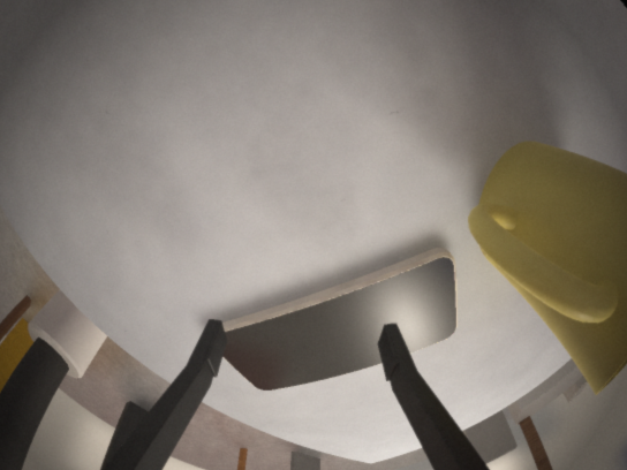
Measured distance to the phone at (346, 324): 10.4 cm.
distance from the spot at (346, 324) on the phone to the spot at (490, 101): 11 cm
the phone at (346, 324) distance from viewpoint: 10.4 cm
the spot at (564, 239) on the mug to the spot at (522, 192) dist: 2.4 cm
